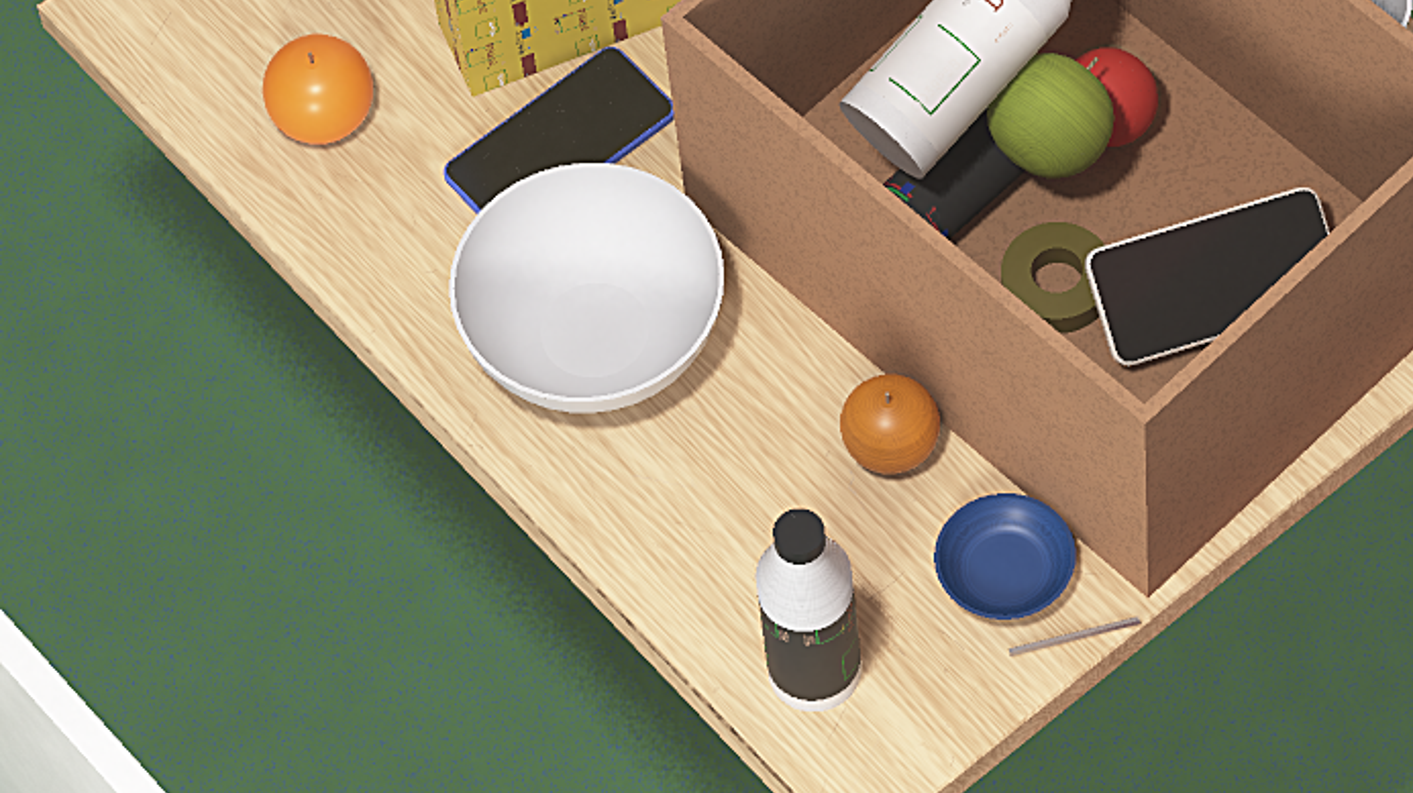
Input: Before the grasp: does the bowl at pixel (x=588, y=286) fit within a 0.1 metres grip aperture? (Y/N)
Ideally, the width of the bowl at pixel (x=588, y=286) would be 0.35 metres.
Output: N
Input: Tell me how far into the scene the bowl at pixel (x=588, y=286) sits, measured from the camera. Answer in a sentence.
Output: The distance between the lens and the bowl at pixel (x=588, y=286) is 4.06 metres.
